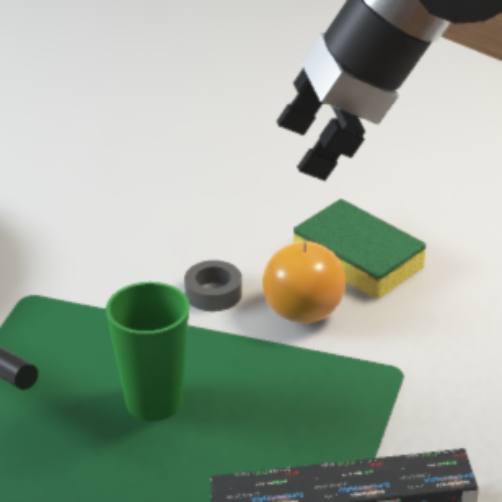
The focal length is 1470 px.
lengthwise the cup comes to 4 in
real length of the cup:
4 in
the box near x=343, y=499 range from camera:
39 in
